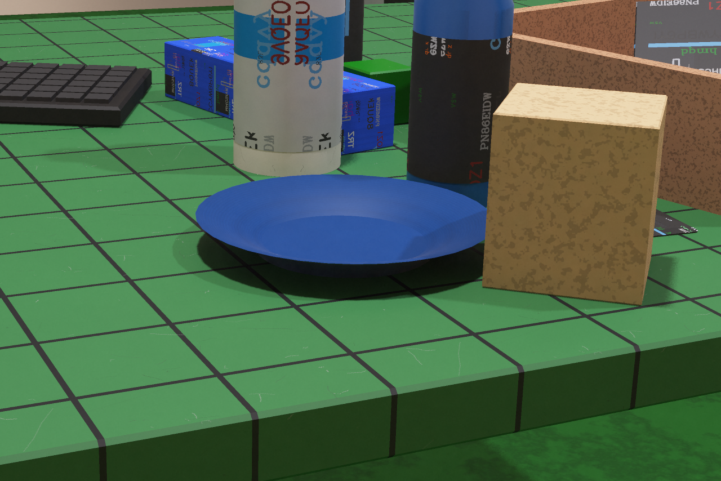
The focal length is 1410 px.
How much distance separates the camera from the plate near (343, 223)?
about 28.8 in

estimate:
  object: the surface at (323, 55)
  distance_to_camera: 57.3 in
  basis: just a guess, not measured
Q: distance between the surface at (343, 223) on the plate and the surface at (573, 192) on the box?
about 5.7 in

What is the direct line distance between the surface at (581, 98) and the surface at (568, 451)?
about 52.9 in

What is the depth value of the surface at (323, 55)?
about 31.9 in

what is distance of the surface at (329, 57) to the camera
about 32.1 in

